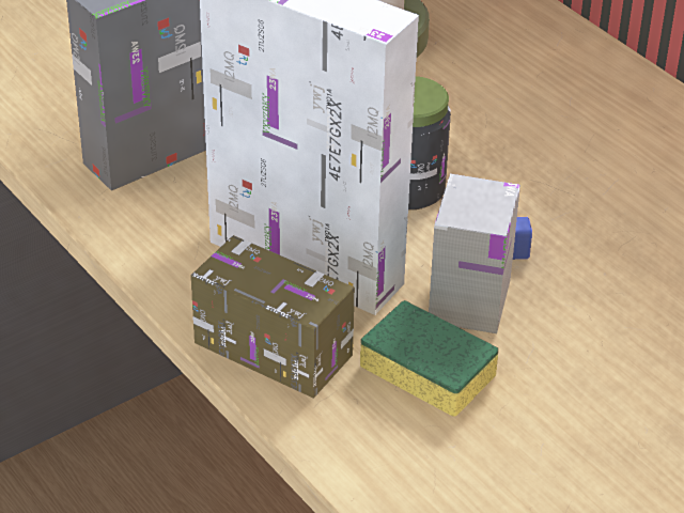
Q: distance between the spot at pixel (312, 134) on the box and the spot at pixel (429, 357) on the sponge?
0.22 meters.

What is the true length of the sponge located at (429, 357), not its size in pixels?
0.11 meters.

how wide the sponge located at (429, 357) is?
0.08 meters.

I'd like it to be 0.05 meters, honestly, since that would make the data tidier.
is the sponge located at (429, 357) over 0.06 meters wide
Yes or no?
Yes.

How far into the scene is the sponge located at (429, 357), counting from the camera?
1.54 meters.

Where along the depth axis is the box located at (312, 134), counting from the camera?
1.54 meters.

